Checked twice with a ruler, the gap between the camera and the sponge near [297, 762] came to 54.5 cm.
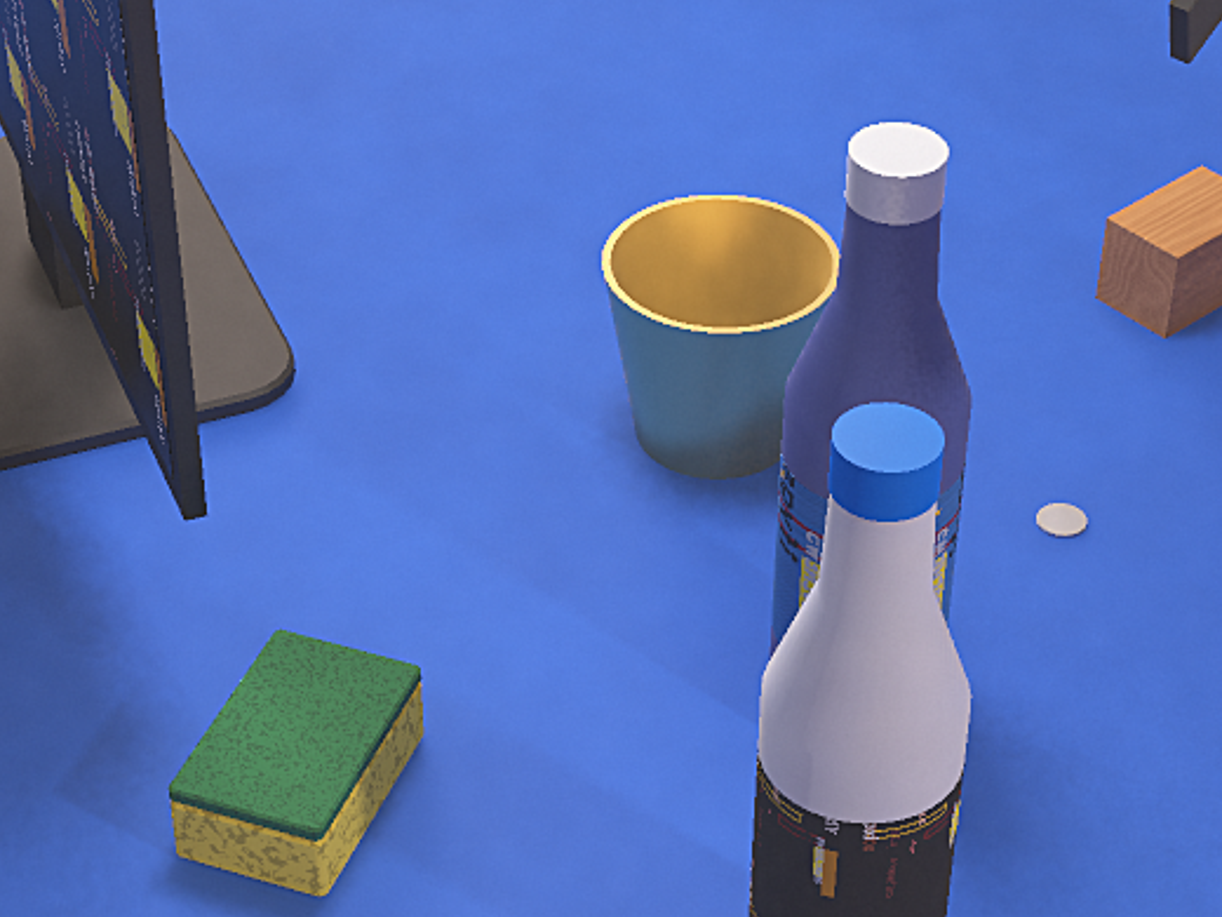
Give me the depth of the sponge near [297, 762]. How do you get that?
Distance from the camera ≈ 54.5 cm (from the question)
No estimate is needed, so the answer is 54.5 cm.
